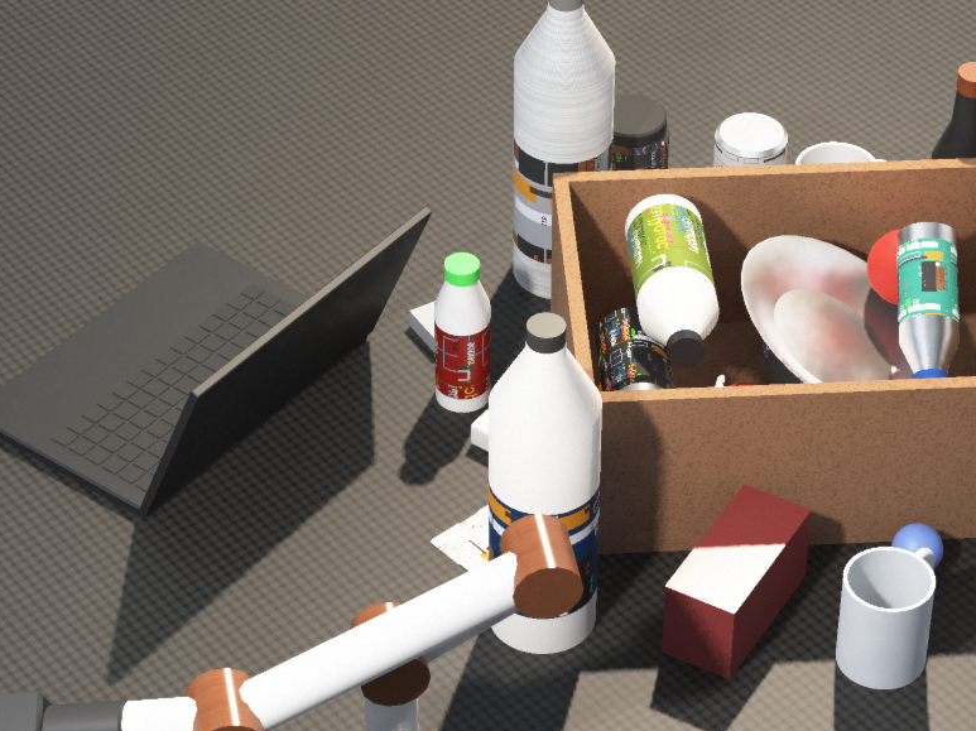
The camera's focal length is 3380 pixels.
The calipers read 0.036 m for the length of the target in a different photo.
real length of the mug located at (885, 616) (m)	0.1
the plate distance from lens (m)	2.9
